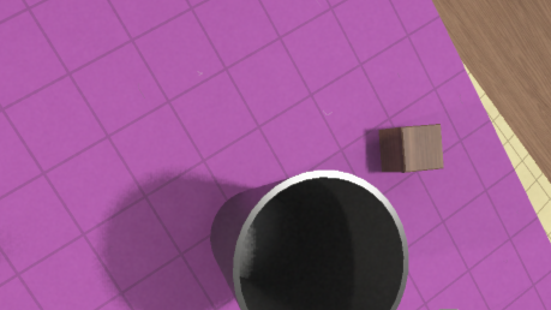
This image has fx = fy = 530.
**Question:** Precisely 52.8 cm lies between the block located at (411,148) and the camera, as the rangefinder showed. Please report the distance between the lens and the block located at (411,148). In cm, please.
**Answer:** Relative to the camera, the block located at (411,148) sits at a depth of 52.8 cm.

